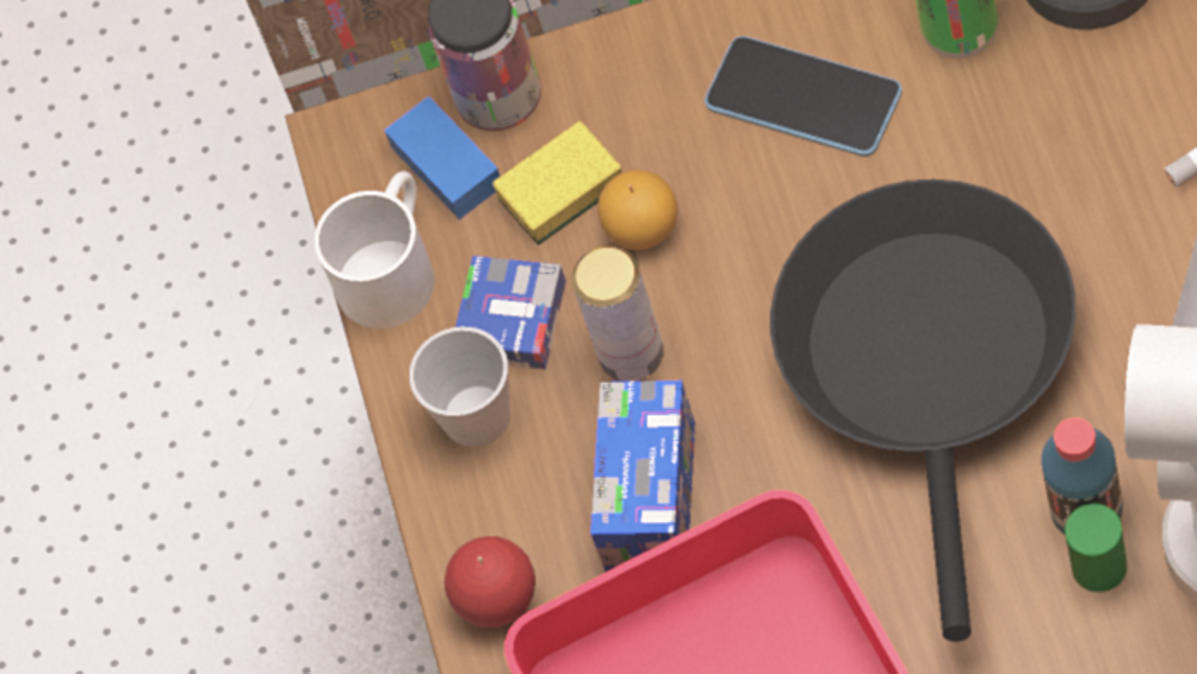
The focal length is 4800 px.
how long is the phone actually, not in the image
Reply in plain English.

Maybe 0.15 meters.

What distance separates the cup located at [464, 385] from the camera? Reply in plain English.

3.8 meters, roughly.

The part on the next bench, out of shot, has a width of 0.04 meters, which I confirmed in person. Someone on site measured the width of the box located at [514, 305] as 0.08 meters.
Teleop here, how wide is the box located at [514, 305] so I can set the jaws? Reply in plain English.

0.08 meters

